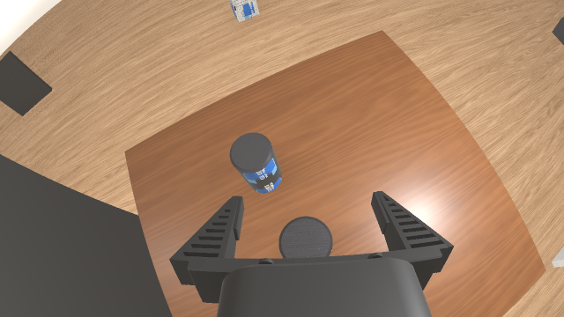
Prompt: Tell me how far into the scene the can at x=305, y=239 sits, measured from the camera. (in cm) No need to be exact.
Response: Approximately 36 cm

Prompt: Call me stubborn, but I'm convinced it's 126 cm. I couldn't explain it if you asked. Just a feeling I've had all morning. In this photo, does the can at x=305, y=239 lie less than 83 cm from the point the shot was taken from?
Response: Yes

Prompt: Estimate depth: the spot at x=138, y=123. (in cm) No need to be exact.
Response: Approximately 162 cm

